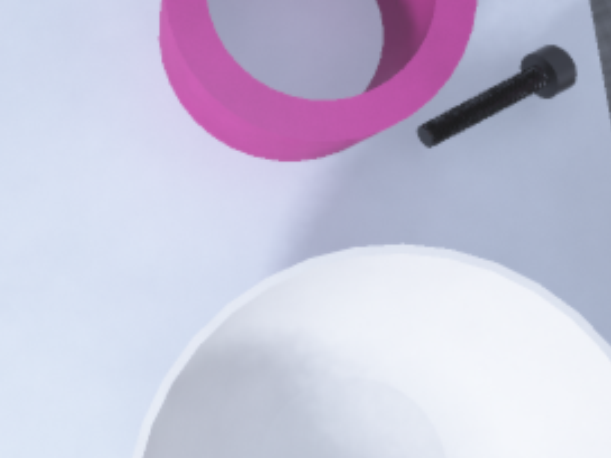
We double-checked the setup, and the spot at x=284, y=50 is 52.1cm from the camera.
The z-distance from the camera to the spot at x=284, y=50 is 52.1cm.
